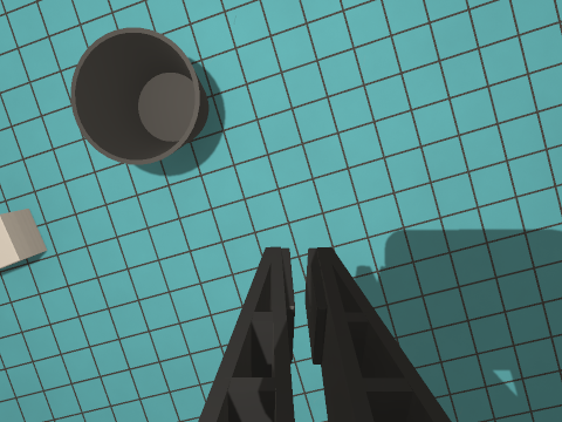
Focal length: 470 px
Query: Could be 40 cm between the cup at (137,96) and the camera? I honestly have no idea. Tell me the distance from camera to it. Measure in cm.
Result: 36.3 cm
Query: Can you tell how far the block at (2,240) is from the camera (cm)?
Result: 35.4 cm
